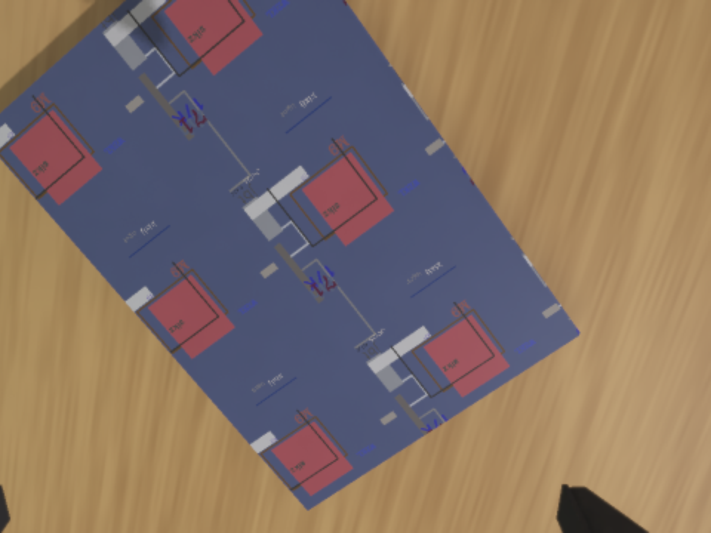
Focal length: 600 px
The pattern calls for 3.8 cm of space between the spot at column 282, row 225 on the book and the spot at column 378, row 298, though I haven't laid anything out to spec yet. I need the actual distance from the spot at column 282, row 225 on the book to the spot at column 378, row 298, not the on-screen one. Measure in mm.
approximately 47 millimetres
